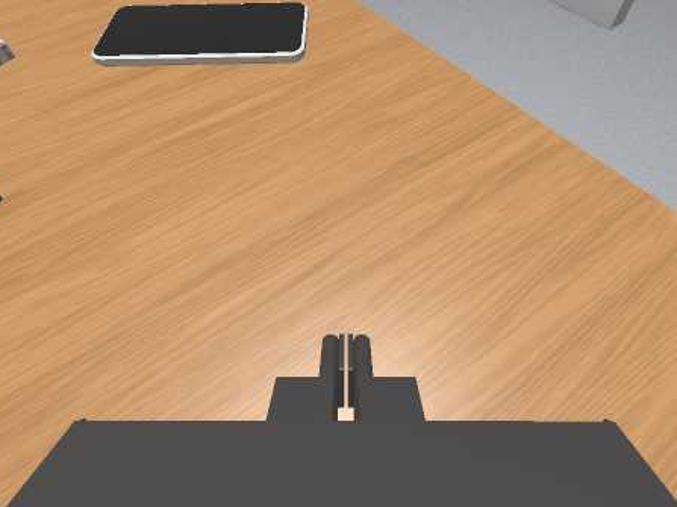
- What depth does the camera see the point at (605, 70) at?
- 164.9 centimetres
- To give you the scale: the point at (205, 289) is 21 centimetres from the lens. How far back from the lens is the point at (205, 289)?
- 21 centimetres
